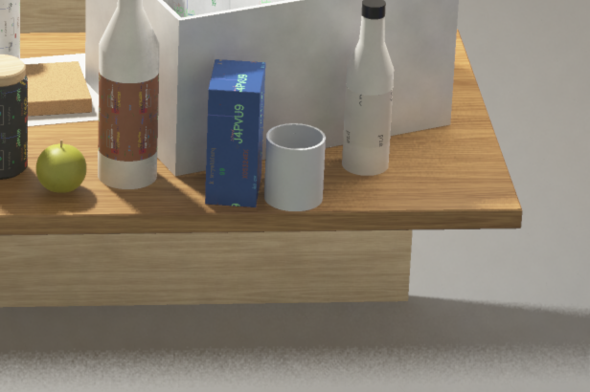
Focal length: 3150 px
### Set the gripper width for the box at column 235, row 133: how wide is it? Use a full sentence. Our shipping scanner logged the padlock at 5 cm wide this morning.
The box at column 235, row 133 has a width of 7 cm.

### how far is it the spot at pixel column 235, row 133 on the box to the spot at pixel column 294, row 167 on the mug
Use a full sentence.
From the spot at pixel column 235, row 133 on the box to the spot at pixel column 294, row 167 on the mug it is 9 cm.

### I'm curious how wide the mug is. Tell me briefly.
The mug has a width of 7 cm.

